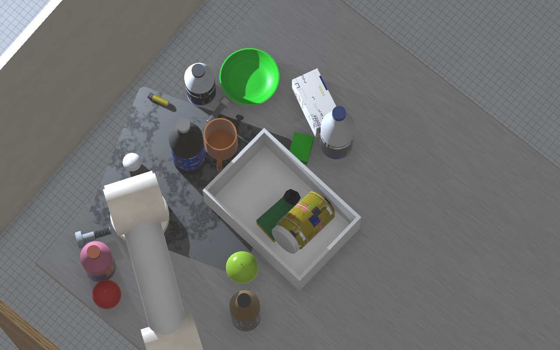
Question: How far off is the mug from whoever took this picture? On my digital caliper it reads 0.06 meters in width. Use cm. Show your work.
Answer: Actual span ≈ 6.0 cm, as given
Edges: (205, 146), (237, 141)
Span in pixels = √((237 − 205)² + (146 − 141)²) = 32 px
Focal length ≈ 2020 px
Distance from the camera = focal length × actual span ÷ span in pixels = 2020 × 6.0 ÷ 32 = 378.8 cm
